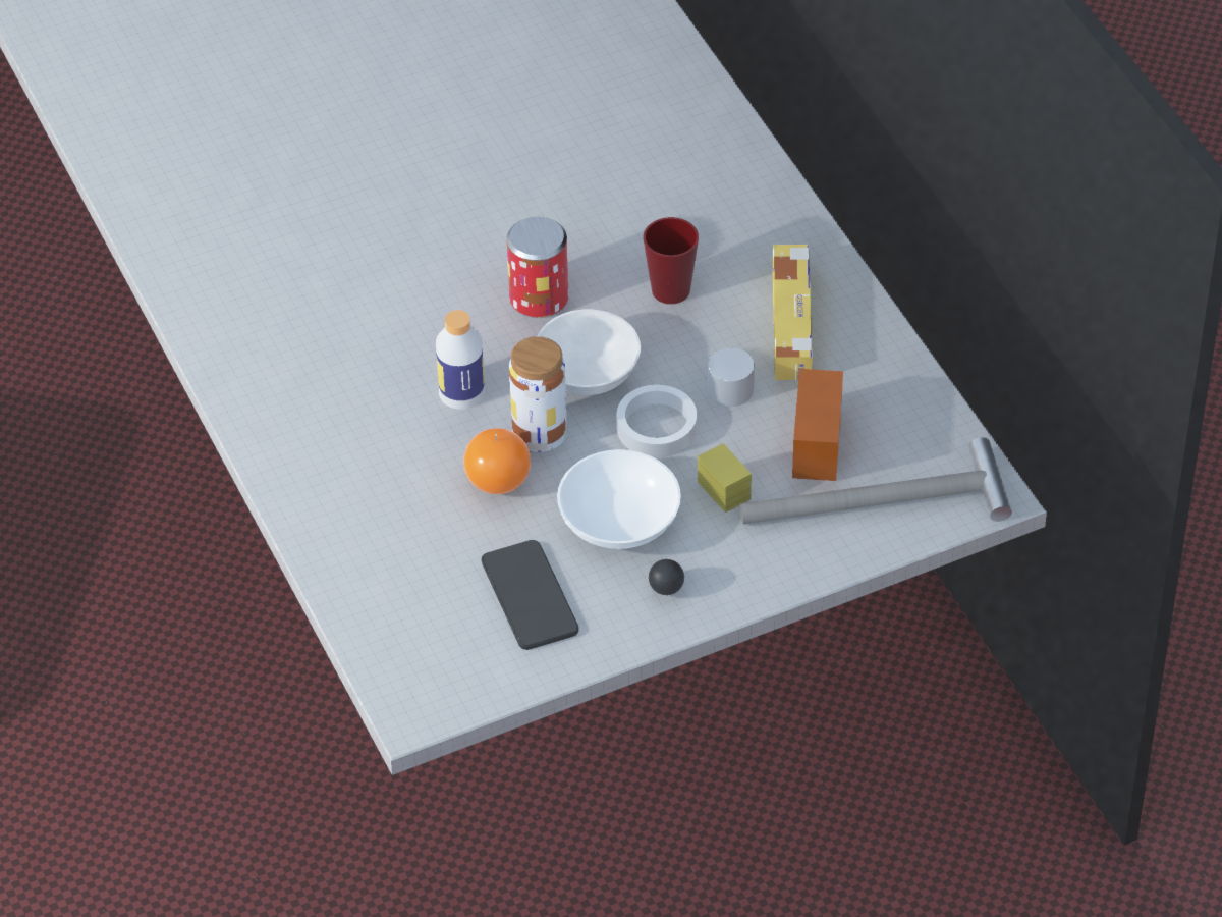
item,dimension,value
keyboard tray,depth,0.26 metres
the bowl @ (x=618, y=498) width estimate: 0.14 metres
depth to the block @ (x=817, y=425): 4.45 metres
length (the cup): 0.11 metres
